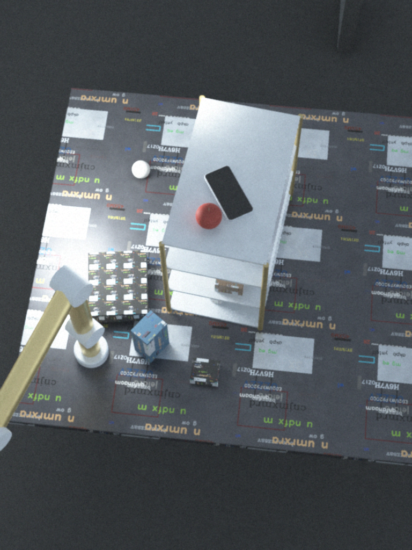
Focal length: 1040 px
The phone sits 9.2 feet from the camera.
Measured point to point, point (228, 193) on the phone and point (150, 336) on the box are 1.6 feet apart.
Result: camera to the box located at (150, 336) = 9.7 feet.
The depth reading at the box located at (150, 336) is 9.7 feet.
